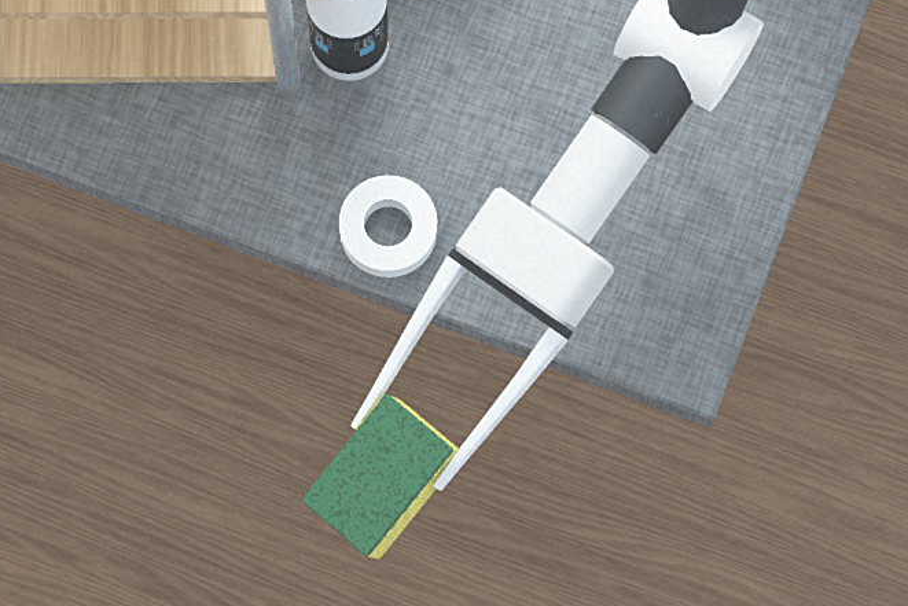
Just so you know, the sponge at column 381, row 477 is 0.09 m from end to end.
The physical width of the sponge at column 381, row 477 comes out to 0.06 m.
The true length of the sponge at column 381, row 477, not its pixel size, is 0.09 m.
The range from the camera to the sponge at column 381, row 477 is 2.19 m.
